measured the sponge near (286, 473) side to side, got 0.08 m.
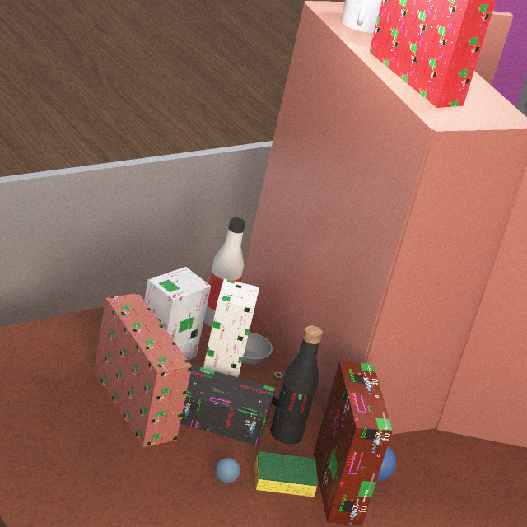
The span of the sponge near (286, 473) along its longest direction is 0.13 m.
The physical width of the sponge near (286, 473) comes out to 0.08 m.
